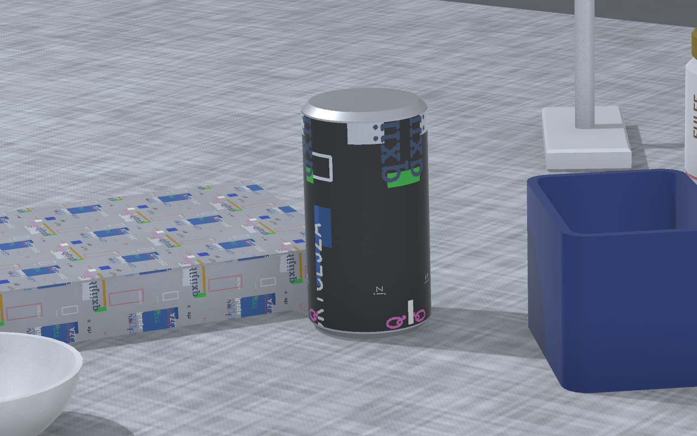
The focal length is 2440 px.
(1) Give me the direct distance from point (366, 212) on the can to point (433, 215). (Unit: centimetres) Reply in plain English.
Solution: Just about 25.7 centimeters.
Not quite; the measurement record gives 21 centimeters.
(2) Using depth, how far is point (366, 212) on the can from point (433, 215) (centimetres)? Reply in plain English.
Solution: 21 centimeters
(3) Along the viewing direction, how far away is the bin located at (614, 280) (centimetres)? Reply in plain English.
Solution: 96.2 centimeters.
